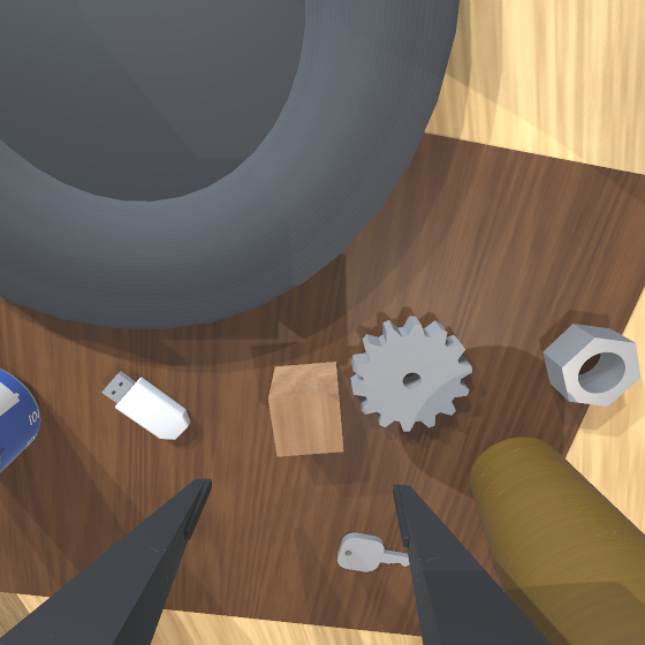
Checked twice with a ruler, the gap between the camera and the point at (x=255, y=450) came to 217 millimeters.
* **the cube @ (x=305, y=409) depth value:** 174 millimeters.
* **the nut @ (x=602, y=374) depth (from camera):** 194 millimeters.
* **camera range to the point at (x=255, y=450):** 217 millimeters.
